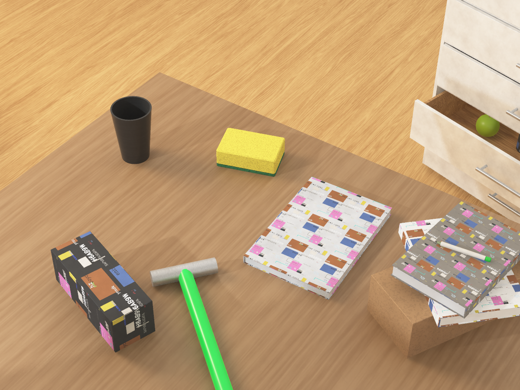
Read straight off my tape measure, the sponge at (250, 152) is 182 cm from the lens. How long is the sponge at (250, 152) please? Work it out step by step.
Distance from the camera ≈ 182.0 cm, as given
Edges: (218, 145), (282, 158)
Size in pixels = √((282 − 218)² + (158 − 145)²) = 65 px
Focal length ≈ 980 px
Physical size = distance from the camera × size in pixels / focal length = 182.0 × 65 / 980 = 12.1 cm
